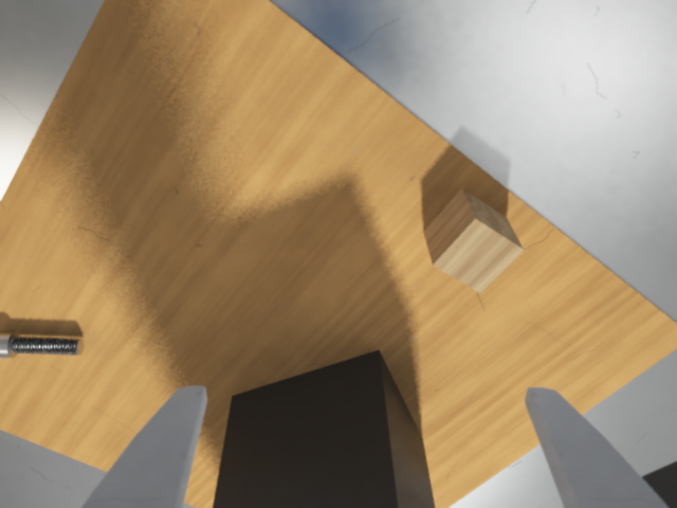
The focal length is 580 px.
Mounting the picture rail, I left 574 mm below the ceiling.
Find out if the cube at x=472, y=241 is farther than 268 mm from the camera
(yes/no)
no

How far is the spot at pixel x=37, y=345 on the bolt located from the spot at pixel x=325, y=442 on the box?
~138 mm

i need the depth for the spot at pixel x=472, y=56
~205 mm

